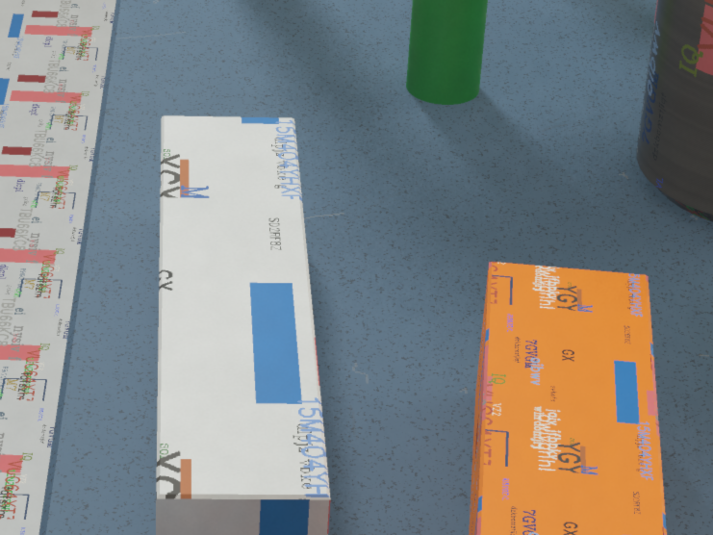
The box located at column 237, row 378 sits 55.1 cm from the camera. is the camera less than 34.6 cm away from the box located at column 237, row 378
no
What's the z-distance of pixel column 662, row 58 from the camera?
about 69.1 cm
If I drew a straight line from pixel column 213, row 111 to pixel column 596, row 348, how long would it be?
about 22.9 cm
